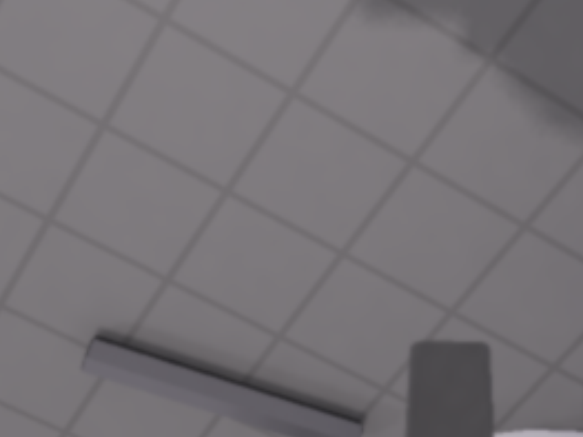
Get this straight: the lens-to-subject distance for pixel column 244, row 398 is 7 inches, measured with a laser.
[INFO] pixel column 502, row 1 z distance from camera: 5 inches
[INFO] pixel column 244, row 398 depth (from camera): 7 inches
